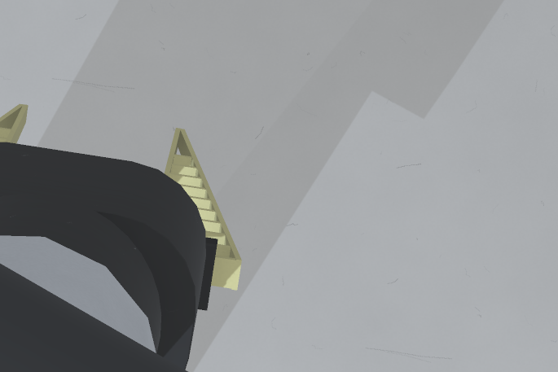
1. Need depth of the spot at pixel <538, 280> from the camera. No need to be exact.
101 cm
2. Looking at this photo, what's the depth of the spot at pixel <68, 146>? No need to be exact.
103 cm
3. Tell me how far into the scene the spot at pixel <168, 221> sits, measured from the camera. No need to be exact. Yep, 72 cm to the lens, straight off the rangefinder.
72 cm
